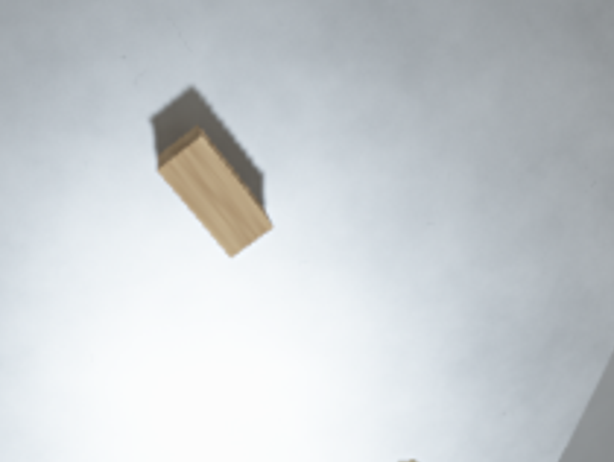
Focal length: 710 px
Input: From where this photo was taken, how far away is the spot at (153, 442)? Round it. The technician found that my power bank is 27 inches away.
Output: The spot at (153, 442) sits about 16 inches away.
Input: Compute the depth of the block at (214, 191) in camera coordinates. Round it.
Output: It's roughly 13 inches from the lens.
